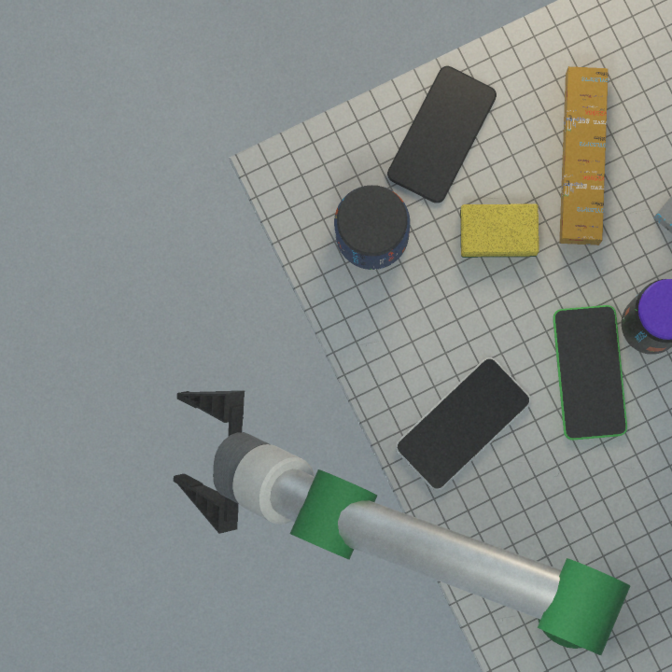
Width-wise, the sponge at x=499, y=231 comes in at 0.06 m.
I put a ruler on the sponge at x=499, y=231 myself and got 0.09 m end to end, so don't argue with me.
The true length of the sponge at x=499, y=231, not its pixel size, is 0.09 m.
